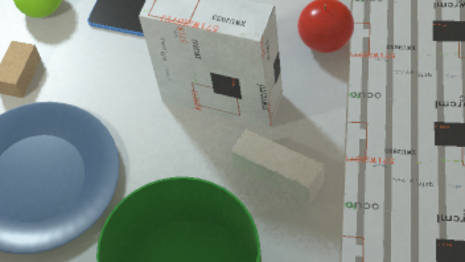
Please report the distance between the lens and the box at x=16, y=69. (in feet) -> 5 feet
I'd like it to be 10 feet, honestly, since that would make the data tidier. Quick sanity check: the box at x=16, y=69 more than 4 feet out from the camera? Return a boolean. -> True
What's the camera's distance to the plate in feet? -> 5 feet
